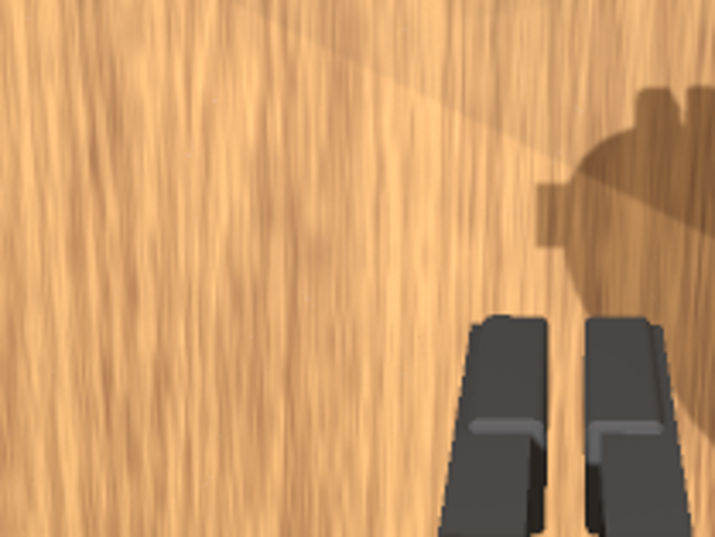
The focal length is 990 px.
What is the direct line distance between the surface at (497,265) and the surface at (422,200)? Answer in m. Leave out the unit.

0.047

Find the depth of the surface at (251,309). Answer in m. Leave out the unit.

0.498

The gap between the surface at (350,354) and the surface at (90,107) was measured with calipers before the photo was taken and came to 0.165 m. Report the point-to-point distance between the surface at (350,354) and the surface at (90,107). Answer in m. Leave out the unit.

0.165

